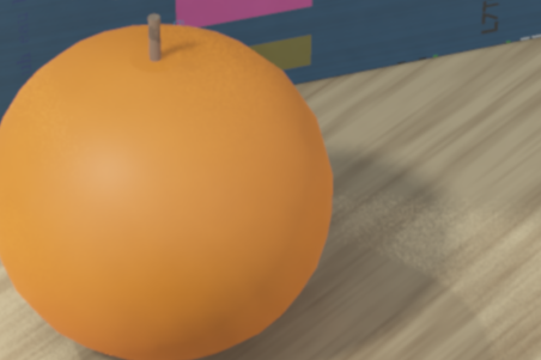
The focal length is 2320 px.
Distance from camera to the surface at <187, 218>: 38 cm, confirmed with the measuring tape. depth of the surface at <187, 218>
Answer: No need to estimate: it's 38 cm.
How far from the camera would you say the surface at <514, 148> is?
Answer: Depth: 47 cm.
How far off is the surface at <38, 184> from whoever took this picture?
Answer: The depth is 38.6 cm.
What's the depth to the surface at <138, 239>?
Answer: 38 cm.
